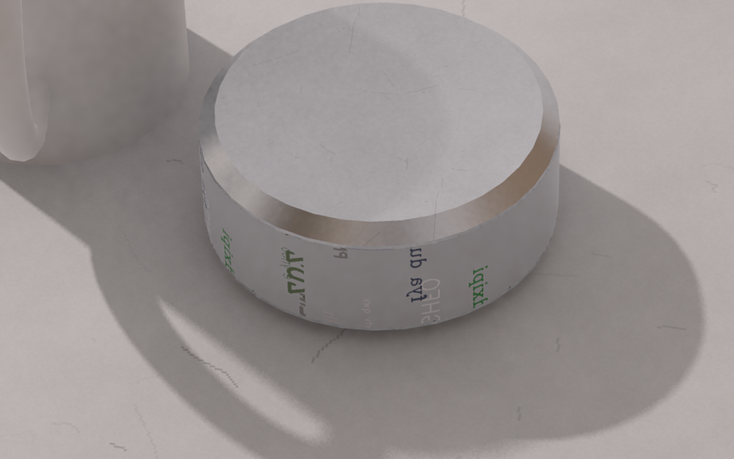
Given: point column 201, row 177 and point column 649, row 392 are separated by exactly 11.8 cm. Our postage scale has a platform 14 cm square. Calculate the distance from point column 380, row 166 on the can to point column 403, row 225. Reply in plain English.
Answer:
2 cm
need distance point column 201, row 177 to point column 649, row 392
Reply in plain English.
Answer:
Straight line: 11.8 cm.
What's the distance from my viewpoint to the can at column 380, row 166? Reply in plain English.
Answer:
The camera is 74 cm from the can at column 380, row 166.
